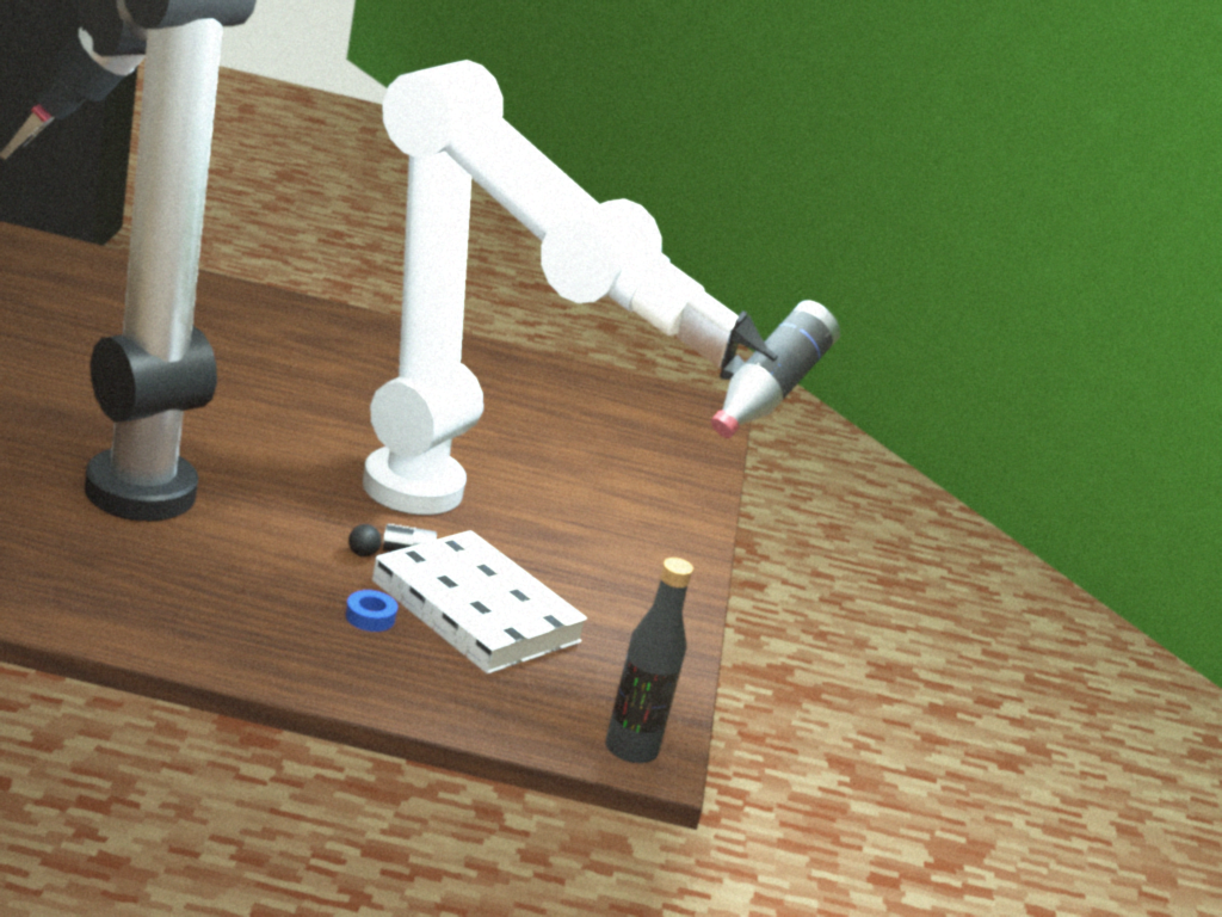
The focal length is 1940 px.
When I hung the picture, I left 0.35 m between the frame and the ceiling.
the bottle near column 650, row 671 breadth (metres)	0.06
